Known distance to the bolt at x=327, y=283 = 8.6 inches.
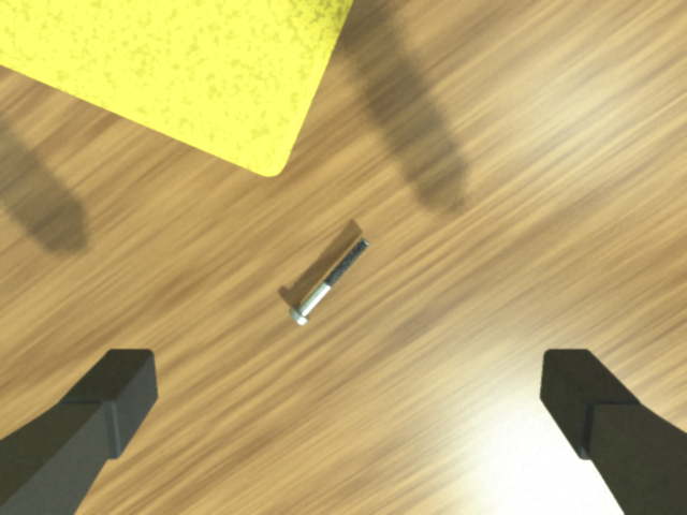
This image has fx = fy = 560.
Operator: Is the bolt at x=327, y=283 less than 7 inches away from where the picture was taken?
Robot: No.
